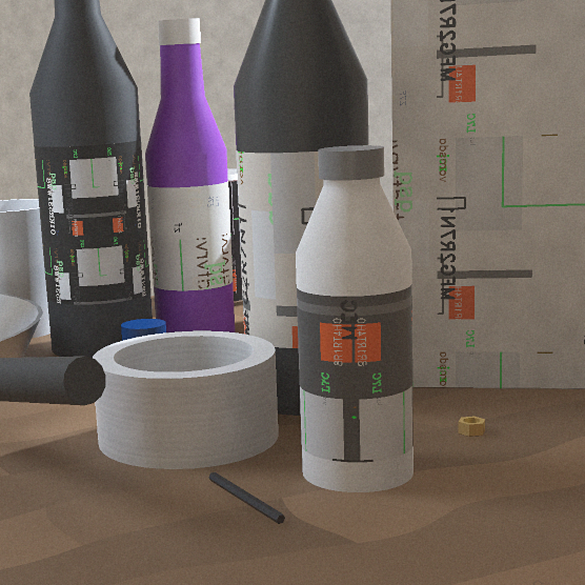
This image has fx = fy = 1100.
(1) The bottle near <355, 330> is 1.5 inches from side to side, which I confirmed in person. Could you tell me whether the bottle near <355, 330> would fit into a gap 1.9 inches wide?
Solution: yes
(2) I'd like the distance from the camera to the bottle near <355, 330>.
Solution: Depth: 14.4 inches.
